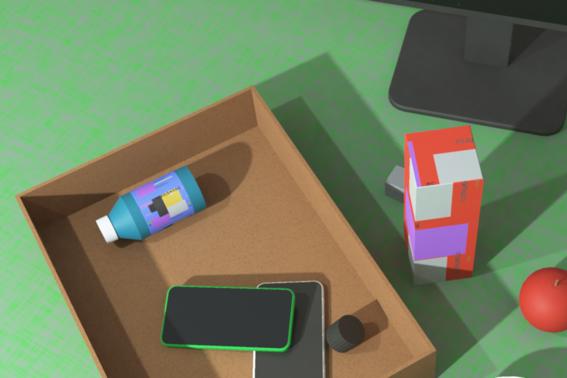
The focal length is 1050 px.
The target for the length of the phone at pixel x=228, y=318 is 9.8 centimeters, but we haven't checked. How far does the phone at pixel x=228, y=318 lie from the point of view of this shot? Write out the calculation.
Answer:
True span: about 14.3 cm
Edge pixels: (164, 315), (293, 320)
Span in pixels = sqrt((293 - 164)^2 + (320 - 315)^2) = 129 px
Depth = focal length * true span / span in pixels = 1050 * 14.3 / 129 = 116.4 cm
